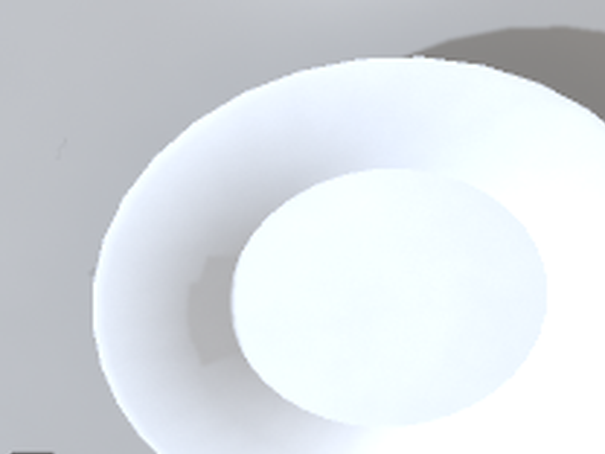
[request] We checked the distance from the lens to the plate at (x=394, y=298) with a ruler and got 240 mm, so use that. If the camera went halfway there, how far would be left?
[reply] 120 mm.
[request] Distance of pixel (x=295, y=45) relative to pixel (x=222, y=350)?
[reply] ~88 mm.
